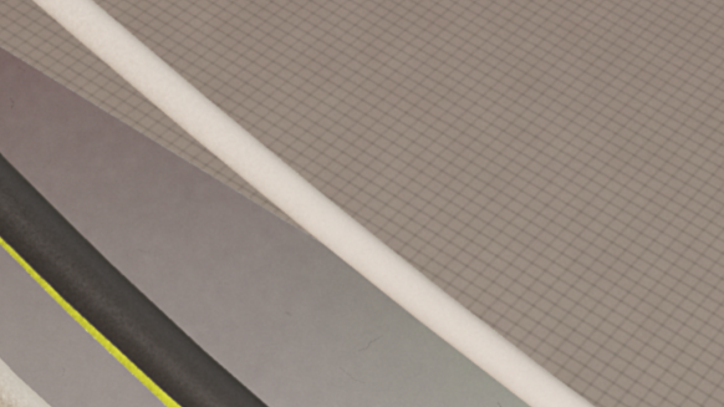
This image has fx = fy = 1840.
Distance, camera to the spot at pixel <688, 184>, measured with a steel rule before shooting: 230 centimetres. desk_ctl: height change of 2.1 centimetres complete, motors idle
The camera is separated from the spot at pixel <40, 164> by 82.2 centimetres.
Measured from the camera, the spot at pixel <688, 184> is 230 centimetres away.
